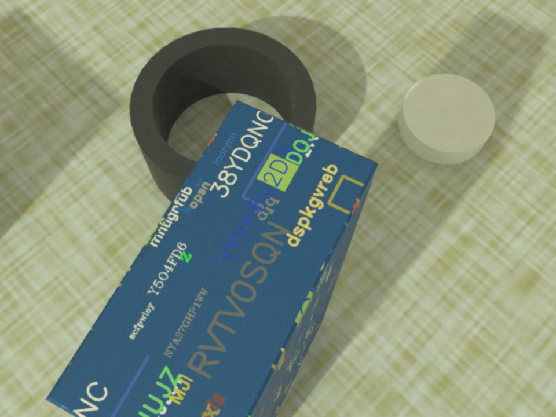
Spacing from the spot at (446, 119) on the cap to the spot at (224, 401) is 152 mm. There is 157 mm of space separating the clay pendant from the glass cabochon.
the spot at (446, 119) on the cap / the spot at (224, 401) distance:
152 mm
